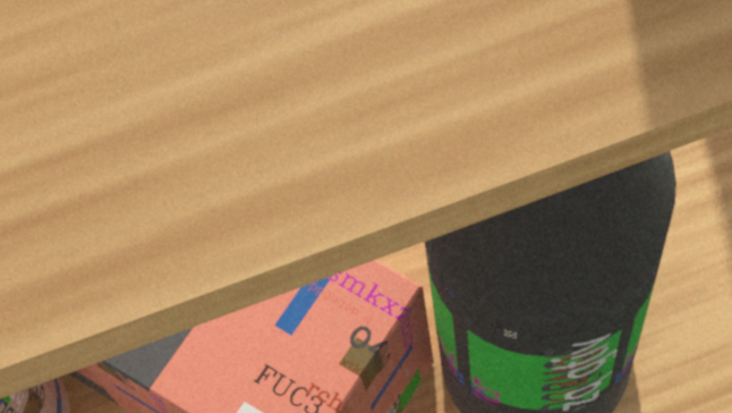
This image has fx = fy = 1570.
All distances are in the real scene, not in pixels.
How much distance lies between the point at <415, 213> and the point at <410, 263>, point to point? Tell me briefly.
Roughly 12.4 inches in a straight line.
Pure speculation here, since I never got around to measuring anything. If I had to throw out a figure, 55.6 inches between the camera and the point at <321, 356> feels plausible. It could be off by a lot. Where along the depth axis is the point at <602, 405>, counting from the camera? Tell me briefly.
Somewhere near 17.9 inches.
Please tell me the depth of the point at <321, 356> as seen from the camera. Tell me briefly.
Somewhere near 16.5 inches.
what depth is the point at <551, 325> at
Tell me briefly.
The camera is 14.4 inches from the point at <551, 325>.
